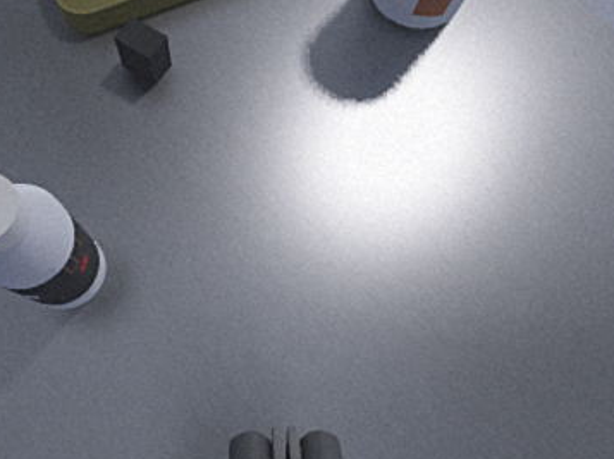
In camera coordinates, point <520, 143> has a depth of 349 mm.
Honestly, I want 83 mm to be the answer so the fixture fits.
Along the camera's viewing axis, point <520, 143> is 349 mm out.
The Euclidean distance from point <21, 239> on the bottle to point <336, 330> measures 178 mm.
